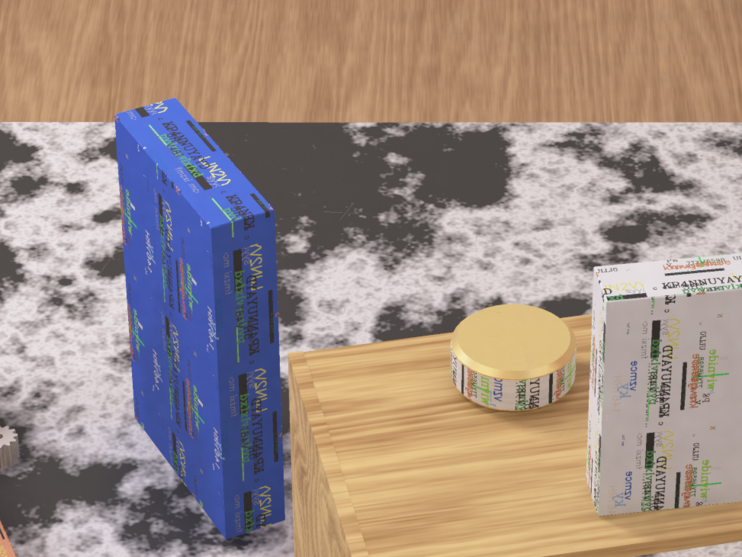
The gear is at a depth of 2.61 m.
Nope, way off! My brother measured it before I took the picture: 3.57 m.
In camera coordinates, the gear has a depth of 3.57 m.
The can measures 0.11 m across.
